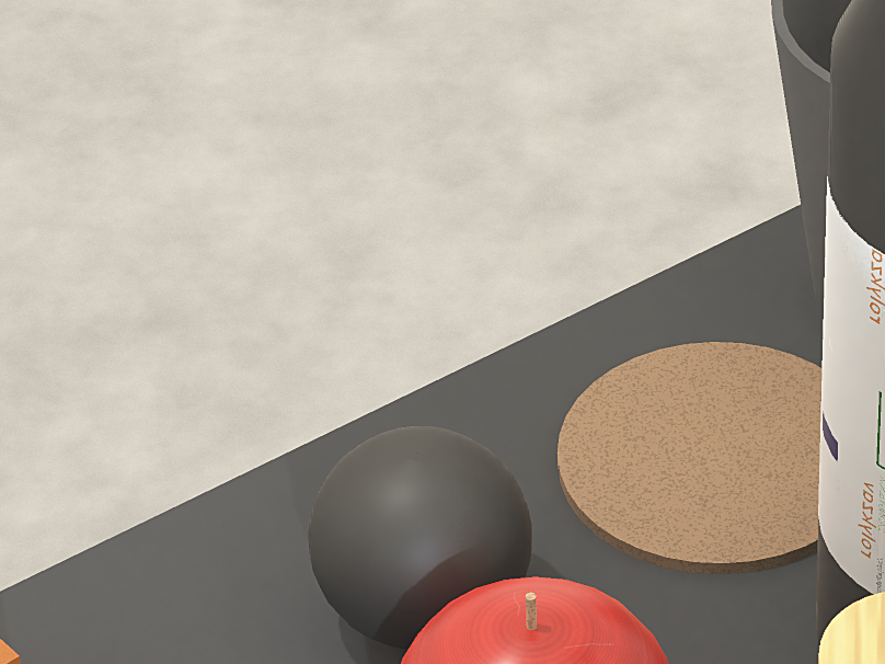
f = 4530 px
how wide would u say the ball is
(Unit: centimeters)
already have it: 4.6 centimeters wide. 4.6 centimeters.
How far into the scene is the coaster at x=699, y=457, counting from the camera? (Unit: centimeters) 100.3 centimeters.
